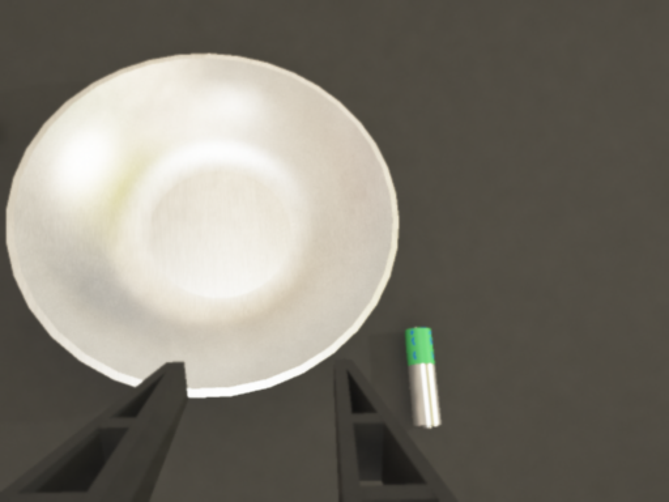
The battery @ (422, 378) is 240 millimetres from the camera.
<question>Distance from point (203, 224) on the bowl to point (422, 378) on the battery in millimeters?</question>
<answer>Approximately 147 millimetres</answer>
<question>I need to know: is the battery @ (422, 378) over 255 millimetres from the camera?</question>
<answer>No</answer>
